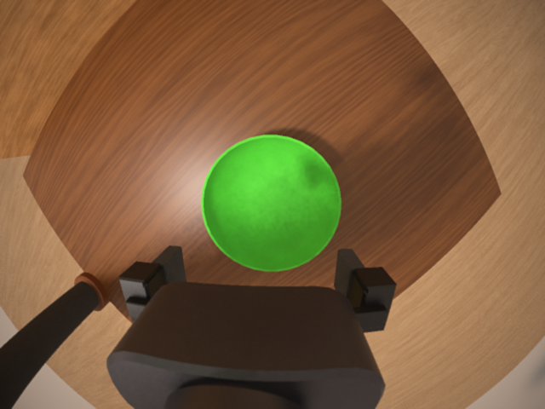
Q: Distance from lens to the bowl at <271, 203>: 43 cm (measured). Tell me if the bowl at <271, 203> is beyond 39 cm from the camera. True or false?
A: true
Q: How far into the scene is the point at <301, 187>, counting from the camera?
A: 42 cm
